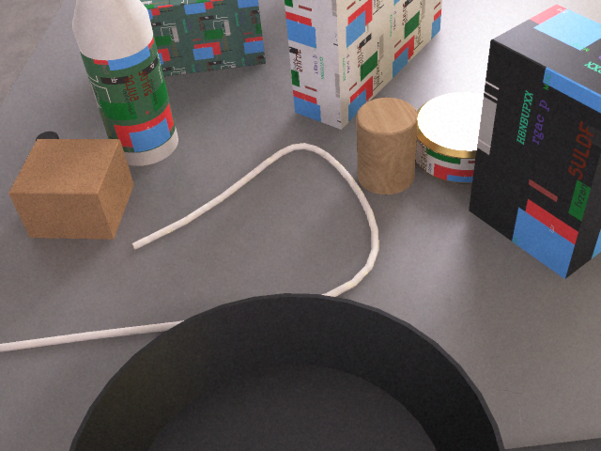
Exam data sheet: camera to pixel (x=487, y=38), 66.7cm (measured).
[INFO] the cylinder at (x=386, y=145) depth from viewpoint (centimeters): 50.1
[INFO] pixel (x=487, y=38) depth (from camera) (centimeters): 66.7
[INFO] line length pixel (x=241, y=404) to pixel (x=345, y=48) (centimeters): 27.1
